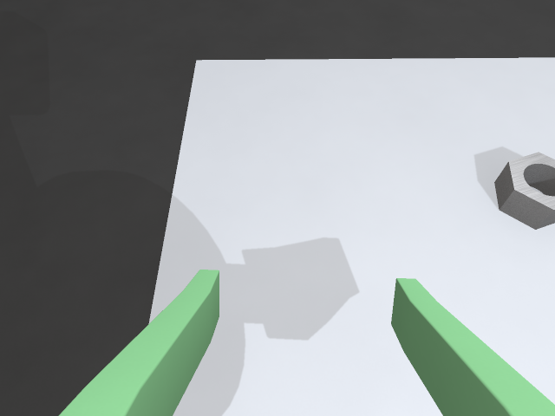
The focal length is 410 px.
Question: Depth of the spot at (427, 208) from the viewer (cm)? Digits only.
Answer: 25.1

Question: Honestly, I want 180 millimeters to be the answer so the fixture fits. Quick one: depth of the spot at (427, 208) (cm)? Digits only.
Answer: 25.1

